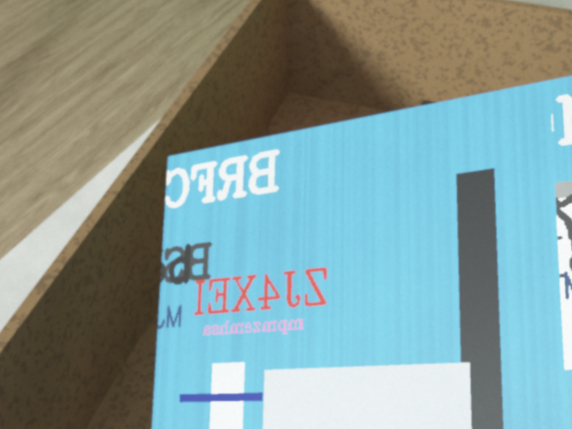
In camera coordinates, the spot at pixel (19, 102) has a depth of 194.7 cm.
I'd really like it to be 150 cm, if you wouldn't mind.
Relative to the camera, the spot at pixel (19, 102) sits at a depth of 194.7 cm.
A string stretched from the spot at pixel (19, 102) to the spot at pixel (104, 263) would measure 173.5 cm.
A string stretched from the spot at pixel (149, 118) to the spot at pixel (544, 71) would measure 154.2 cm.
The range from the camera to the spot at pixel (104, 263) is 31.1 cm.
